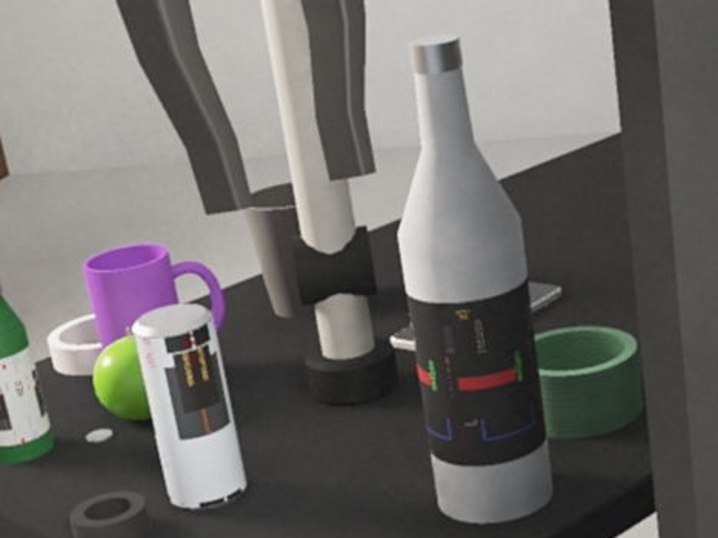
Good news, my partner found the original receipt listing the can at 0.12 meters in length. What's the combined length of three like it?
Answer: 0.36 meters
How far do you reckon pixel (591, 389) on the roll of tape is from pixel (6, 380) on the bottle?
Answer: 0.371 meters
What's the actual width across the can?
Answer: 0.043 meters
